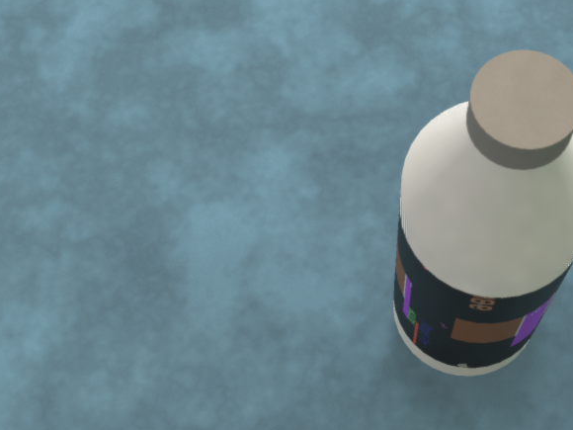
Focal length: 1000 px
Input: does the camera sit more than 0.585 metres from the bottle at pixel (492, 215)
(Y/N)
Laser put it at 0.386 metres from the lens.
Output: N
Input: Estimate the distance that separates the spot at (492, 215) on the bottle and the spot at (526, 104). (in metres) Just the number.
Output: 0.053
